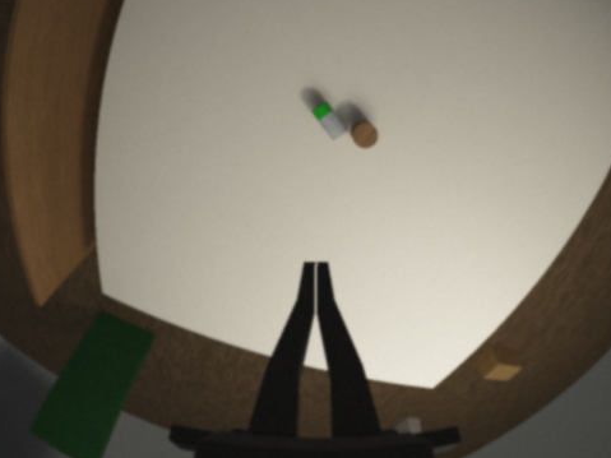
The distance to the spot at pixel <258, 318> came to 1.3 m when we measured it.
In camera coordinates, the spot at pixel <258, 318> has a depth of 1.3 m.
